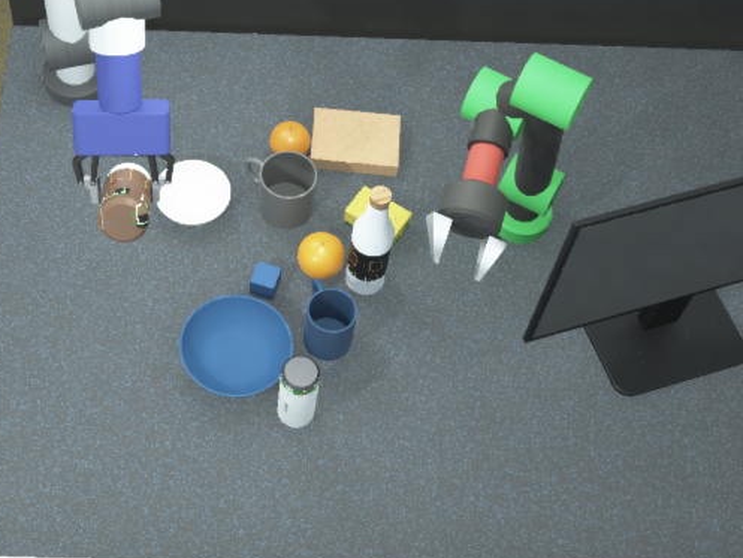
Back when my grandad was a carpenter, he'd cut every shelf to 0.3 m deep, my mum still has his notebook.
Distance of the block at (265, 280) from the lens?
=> About 2 m.
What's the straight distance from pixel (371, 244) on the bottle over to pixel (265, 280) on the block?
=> About 0.18 m.
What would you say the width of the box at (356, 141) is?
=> 0.14 m
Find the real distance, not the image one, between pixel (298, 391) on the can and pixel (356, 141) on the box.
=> About 0.51 m apart.
